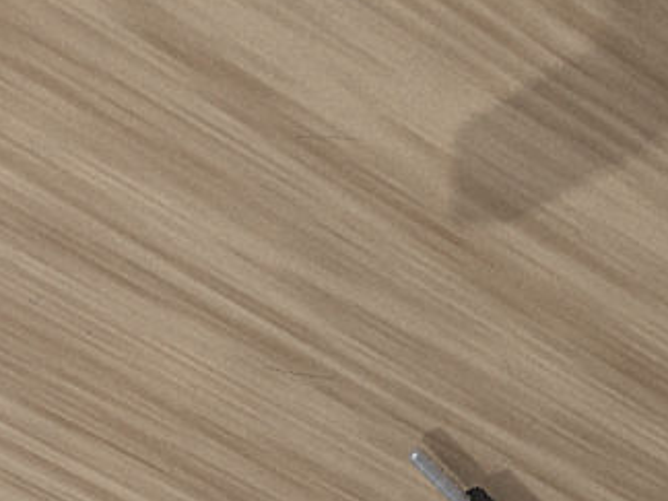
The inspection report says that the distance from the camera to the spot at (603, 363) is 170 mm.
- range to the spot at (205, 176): 161 mm
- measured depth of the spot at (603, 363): 170 mm
